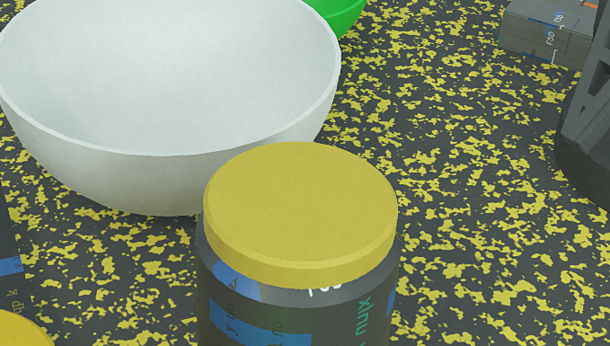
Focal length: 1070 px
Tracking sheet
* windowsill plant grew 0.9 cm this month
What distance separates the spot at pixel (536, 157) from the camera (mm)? 672 millimetres
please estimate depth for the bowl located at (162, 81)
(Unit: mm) 686 millimetres
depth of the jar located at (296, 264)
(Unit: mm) 417 millimetres
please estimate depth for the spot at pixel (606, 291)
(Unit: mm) 581 millimetres
